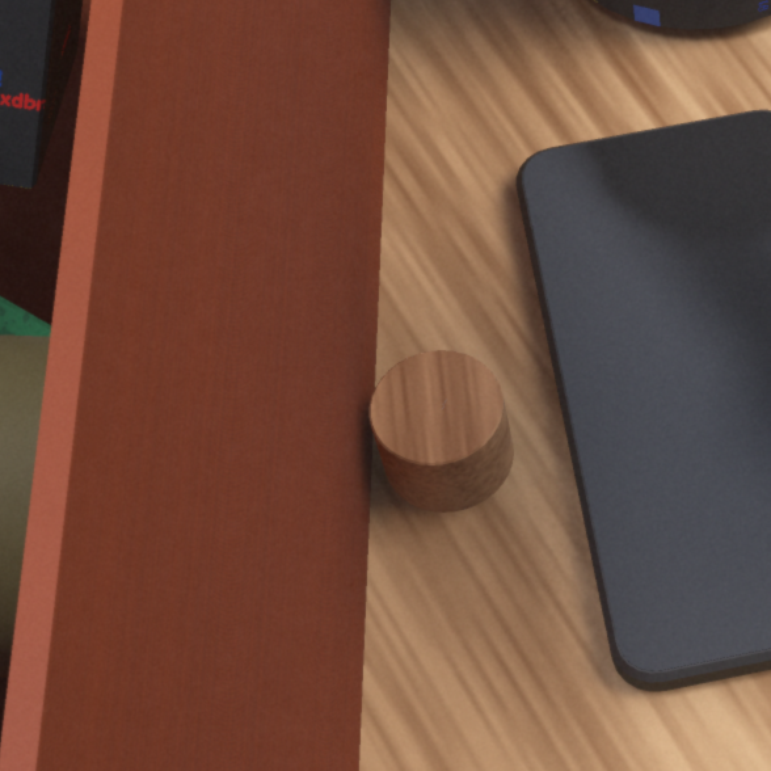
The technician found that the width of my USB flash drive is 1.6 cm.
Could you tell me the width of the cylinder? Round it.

3 cm

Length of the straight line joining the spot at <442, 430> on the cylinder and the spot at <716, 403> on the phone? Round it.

6 cm

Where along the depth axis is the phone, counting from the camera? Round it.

56 cm

